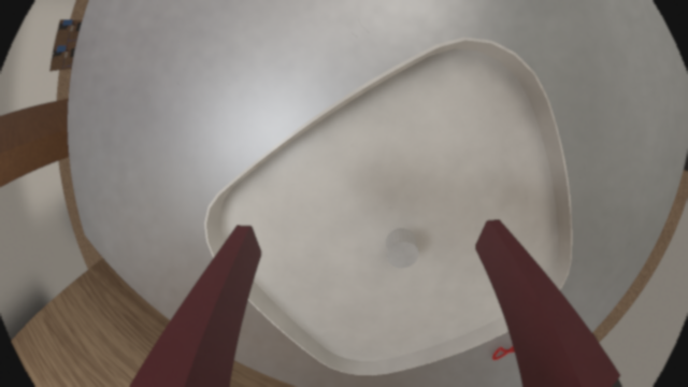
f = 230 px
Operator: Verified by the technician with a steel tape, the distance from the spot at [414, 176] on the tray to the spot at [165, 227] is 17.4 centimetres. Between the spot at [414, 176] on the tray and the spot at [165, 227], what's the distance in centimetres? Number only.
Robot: 17.4
